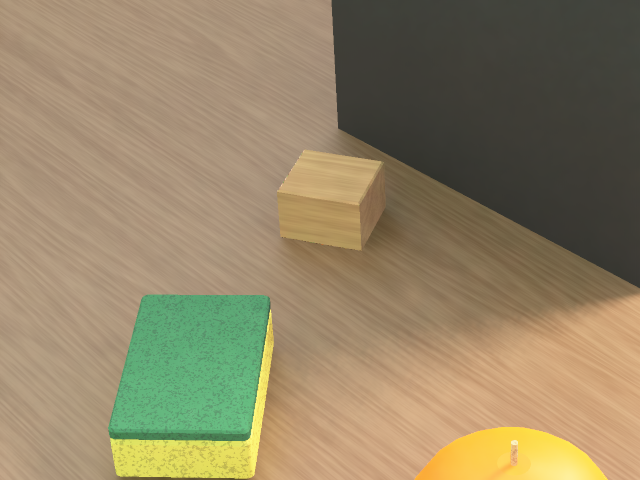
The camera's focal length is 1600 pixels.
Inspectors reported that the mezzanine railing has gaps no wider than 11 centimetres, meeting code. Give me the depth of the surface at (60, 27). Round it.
roughly 100 centimetres
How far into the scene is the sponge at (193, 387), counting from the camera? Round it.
roughly 68 centimetres
